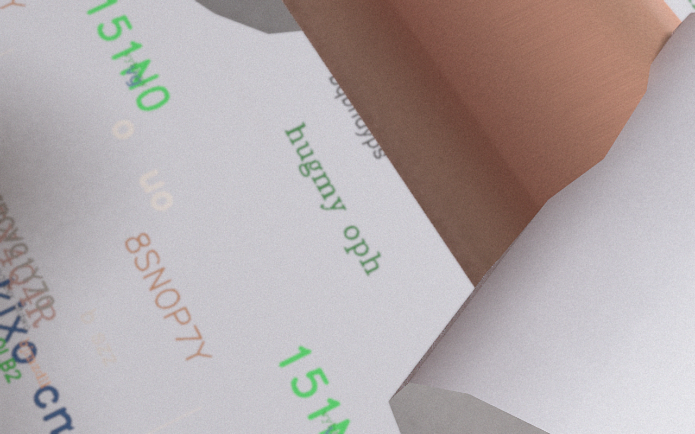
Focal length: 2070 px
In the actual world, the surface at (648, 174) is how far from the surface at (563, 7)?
5.6cm
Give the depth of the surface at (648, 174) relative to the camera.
41.3cm
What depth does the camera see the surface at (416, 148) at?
46.3cm
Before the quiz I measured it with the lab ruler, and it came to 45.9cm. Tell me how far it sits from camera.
45.9cm
